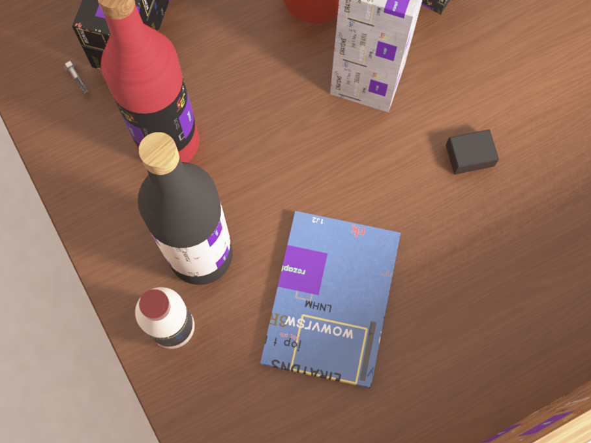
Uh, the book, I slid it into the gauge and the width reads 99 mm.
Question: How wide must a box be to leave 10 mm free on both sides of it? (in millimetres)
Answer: 119 mm

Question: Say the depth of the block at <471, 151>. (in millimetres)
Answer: ~730 mm

